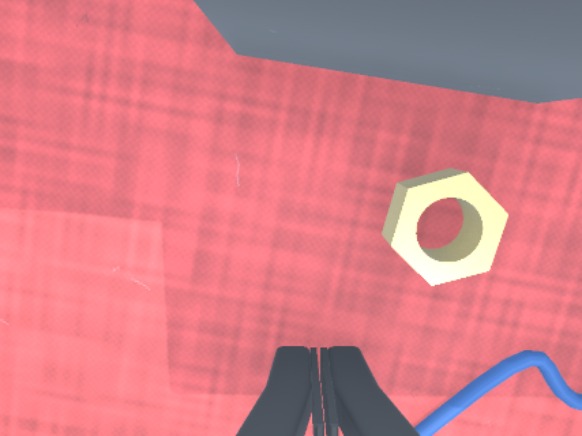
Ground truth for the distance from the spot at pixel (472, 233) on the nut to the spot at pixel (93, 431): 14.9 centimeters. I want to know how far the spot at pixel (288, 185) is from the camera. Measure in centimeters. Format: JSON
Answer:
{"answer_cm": 14.6}
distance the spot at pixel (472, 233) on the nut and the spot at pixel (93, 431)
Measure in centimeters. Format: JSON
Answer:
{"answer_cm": 14.9}
